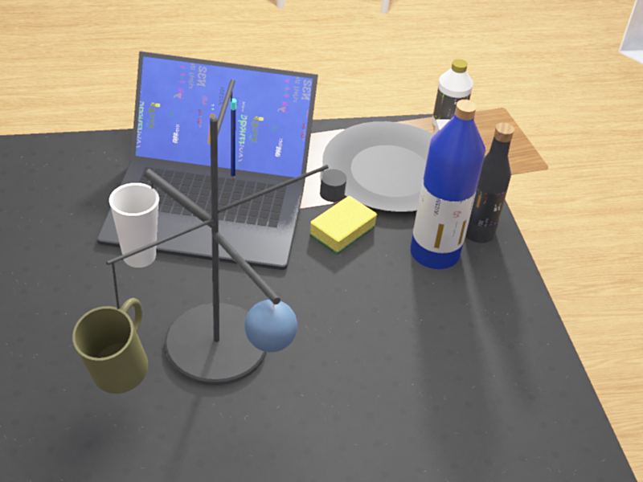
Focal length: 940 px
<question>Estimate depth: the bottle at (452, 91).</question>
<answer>~6 ft</answer>
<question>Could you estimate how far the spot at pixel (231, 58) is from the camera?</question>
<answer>~10.4 ft</answer>
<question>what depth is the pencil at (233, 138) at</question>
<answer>~4.3 ft</answer>
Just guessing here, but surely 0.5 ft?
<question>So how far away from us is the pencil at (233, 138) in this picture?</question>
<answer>~4.3 ft</answer>
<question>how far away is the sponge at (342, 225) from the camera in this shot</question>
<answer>~5.3 ft</answer>
